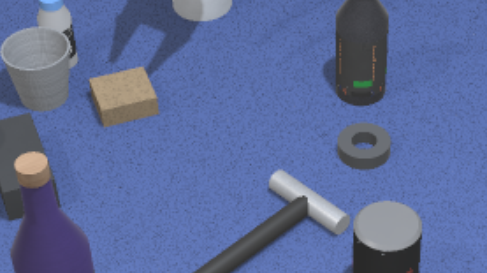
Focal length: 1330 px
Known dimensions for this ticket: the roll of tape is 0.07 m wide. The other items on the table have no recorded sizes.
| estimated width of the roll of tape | 0.07 m. |
